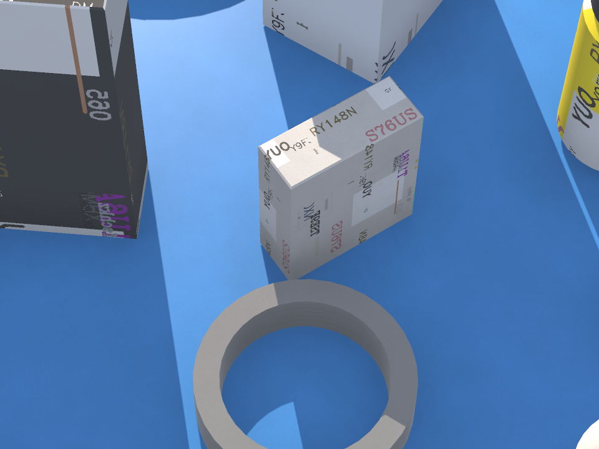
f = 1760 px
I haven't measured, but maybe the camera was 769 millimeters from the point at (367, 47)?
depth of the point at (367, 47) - 863 millimeters.
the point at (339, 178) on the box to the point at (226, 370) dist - 103 millimeters.
